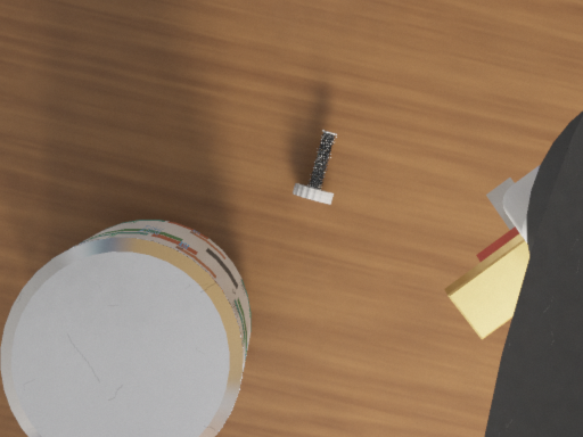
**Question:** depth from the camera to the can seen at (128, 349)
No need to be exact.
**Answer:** About 21 in.

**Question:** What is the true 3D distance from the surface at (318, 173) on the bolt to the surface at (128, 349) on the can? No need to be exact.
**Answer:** Close to 5 in.

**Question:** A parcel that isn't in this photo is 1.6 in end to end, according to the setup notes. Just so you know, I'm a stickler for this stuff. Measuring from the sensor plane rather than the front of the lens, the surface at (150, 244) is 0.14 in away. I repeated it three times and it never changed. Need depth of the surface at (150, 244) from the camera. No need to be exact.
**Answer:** 0.14 in can't be right. It looks like about 21 in.

